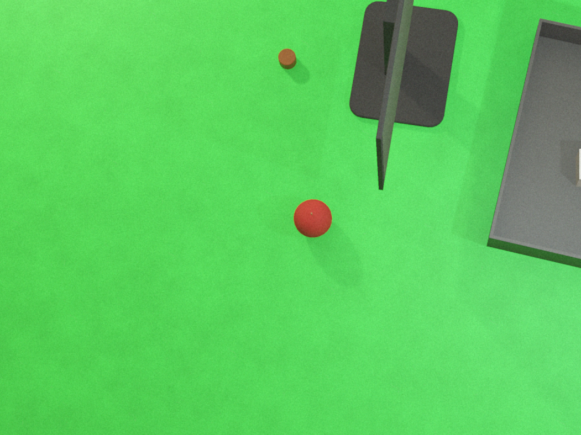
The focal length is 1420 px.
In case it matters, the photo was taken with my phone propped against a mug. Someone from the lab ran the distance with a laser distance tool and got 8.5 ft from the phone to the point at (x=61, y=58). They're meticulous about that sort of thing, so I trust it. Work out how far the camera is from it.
8.5 ft
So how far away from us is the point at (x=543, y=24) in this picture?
8.1 ft
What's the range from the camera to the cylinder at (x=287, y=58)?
8.3 ft
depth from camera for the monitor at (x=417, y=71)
8.3 ft
